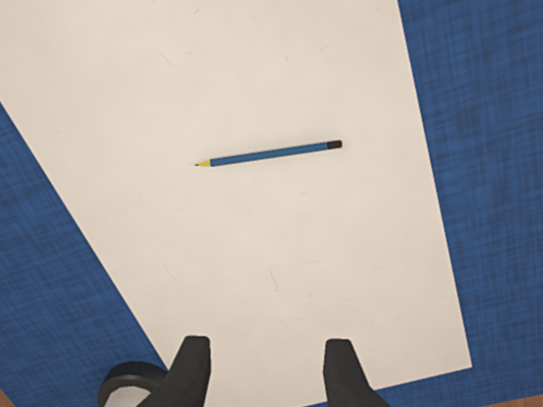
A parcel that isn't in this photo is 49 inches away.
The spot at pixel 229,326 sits 15.6 inches from the camera.
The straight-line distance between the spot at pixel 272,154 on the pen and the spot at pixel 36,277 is 11.4 inches.
